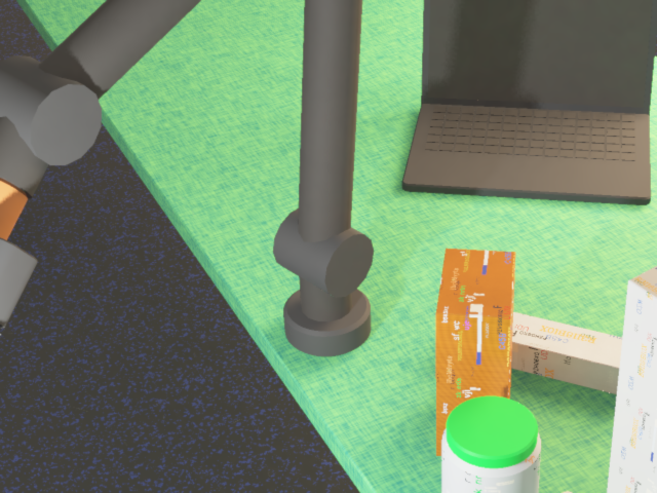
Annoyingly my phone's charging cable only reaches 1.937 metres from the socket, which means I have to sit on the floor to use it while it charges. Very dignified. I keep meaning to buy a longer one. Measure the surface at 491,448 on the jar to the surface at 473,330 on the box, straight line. The 3D distance between the surface at 491,448 on the jar and the surface at 473,330 on the box comes to 0.112 metres.
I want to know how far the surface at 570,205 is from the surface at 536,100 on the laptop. The segment joining the surface at 536,100 on the laptop and the surface at 570,205 has a length of 0.218 metres.
